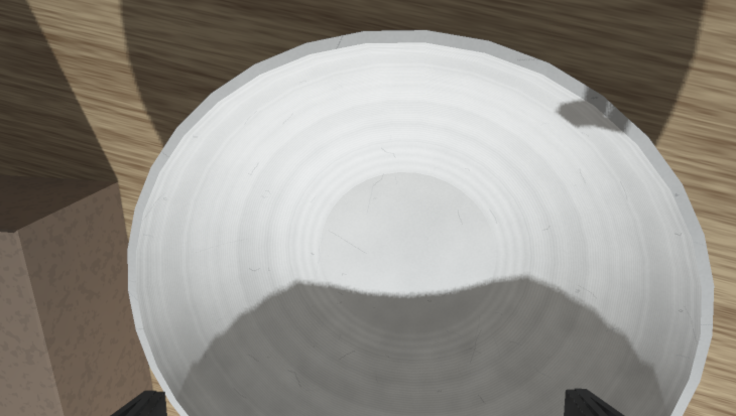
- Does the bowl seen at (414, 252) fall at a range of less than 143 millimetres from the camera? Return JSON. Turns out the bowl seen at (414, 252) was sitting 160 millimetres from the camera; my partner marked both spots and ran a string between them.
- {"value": false}
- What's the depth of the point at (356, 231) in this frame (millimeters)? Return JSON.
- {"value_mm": 160}
